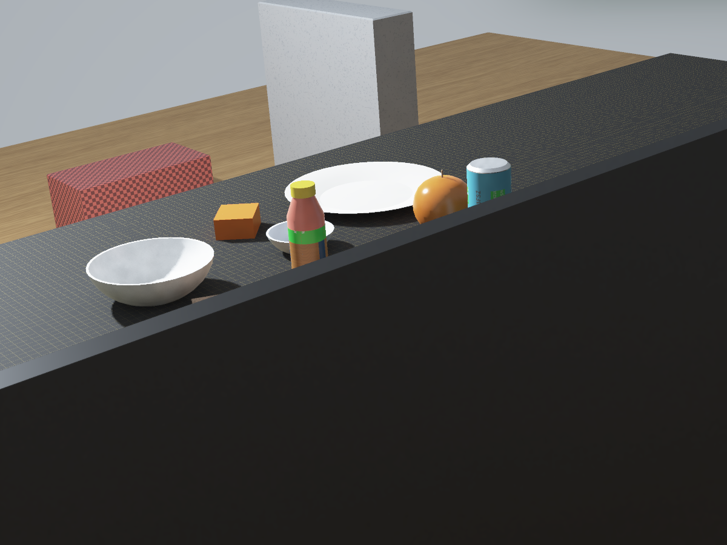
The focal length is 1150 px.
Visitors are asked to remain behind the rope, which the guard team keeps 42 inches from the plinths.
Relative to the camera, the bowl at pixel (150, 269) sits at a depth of 57.6 inches.
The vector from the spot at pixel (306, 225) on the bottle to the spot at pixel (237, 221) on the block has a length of 9 inches.
